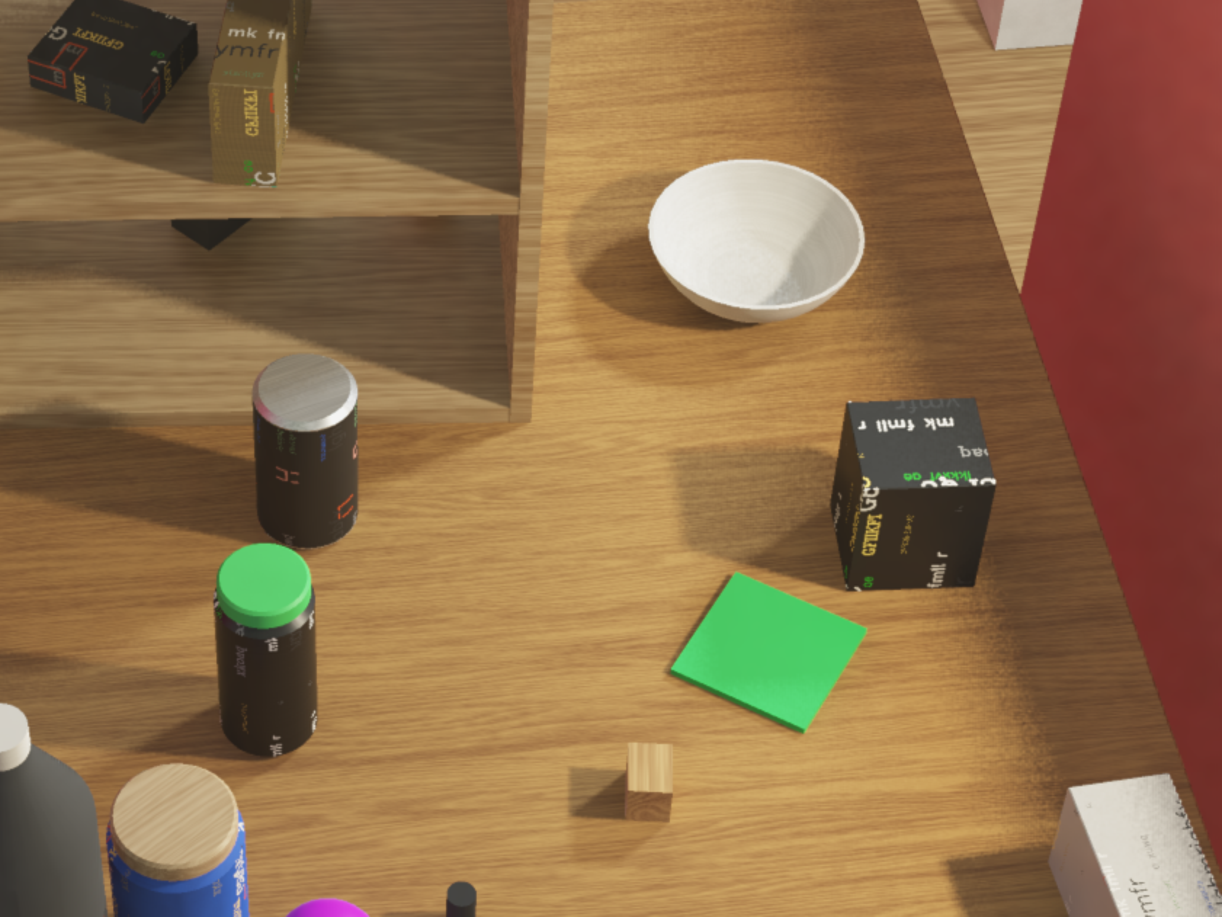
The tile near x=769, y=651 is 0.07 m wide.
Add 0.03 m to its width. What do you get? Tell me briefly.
Going by the figure you gave, it's 0.1 m.
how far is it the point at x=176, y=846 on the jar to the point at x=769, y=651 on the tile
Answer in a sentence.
The vector from the point at x=176, y=846 on the jar to the point at x=769, y=651 on the tile has a length of 0.36 m.
